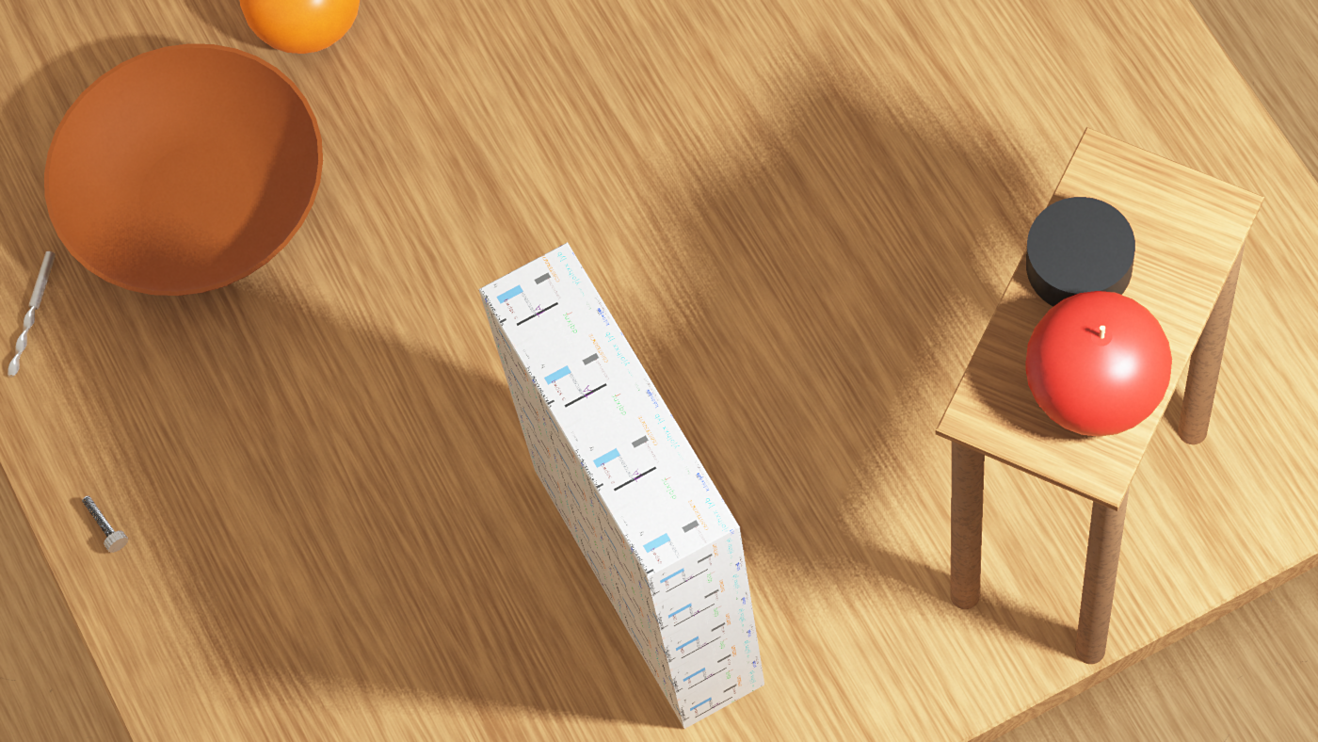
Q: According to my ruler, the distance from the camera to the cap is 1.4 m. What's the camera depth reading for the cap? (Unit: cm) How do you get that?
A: Depth = 140.0 cm (from the question)
So the depth is 140.0 cm.
